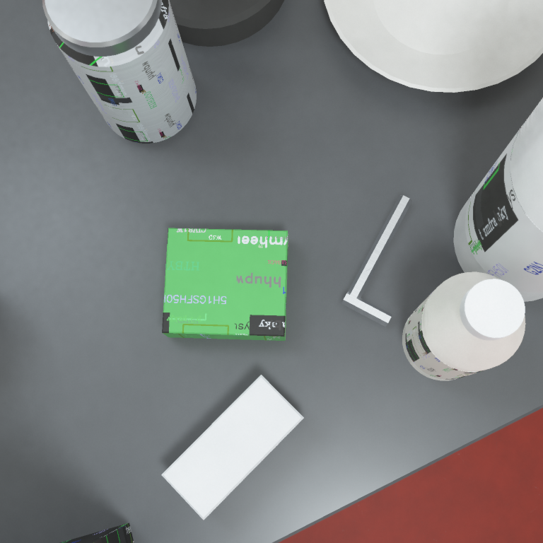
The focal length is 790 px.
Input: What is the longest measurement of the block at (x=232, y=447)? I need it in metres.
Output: 0.09
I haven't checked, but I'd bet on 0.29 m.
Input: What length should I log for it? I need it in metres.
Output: 0.09
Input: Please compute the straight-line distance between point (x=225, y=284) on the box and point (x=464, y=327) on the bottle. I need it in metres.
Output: 0.179
